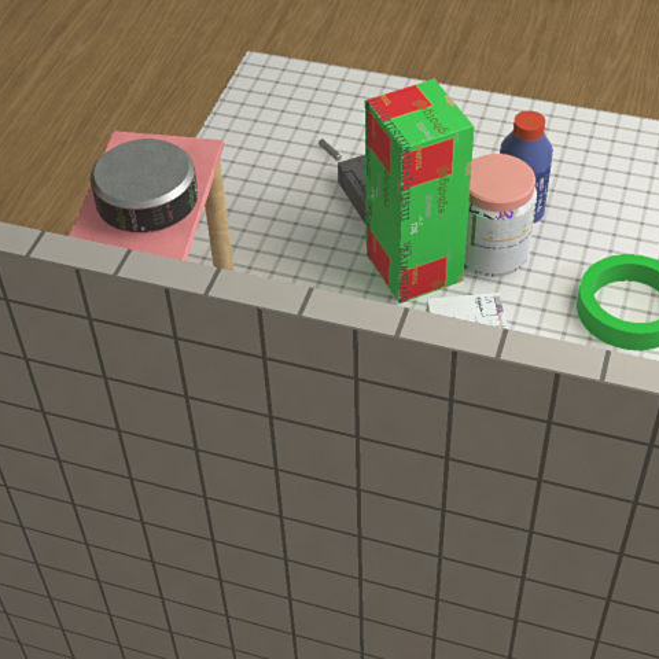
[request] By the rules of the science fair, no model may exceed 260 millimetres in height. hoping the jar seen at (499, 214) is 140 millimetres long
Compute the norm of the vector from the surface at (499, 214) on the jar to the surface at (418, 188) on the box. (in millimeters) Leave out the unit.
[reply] 100
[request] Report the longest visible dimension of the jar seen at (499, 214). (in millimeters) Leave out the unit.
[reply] 114
